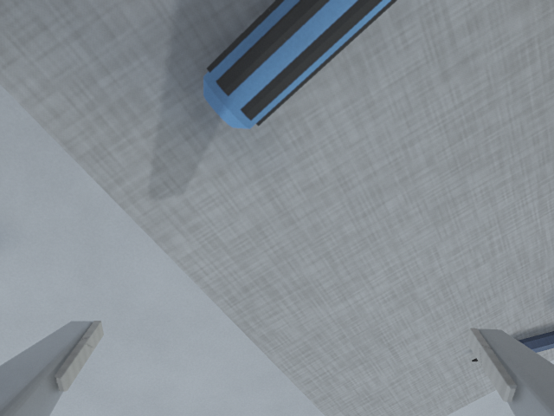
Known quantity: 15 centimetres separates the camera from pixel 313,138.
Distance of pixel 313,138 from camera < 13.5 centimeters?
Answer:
No.
